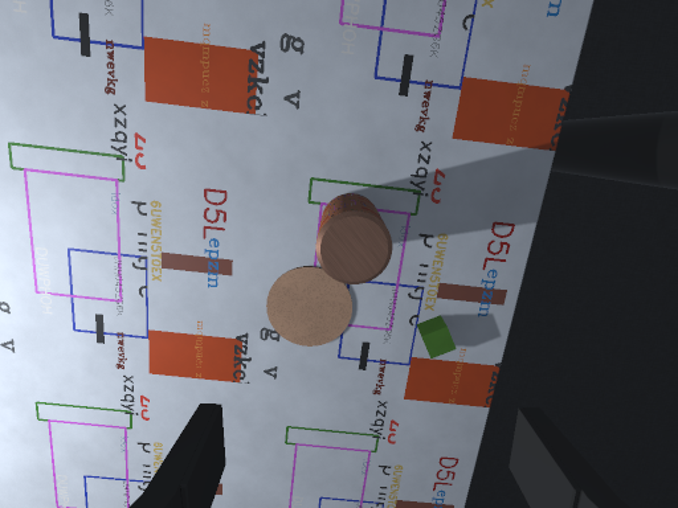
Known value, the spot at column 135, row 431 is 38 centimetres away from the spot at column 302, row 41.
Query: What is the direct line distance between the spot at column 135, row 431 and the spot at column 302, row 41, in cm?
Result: 38 centimetres
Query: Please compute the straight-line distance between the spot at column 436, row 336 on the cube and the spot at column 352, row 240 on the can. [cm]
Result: about 13.9 centimetres
